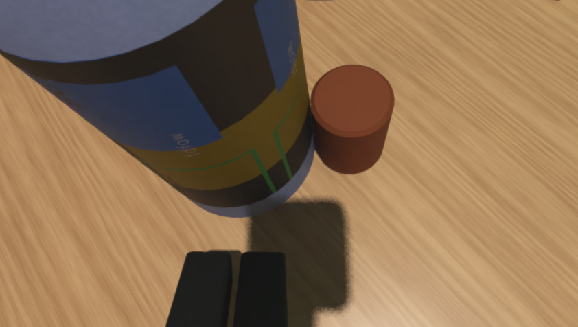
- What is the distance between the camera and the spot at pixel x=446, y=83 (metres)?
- 0.155 meters
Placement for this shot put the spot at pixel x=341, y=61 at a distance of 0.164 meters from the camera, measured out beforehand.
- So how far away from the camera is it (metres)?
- 0.164 meters
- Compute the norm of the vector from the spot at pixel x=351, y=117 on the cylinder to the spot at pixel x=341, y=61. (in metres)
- 0.056 meters
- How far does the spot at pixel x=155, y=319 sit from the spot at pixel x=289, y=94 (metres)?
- 0.093 meters
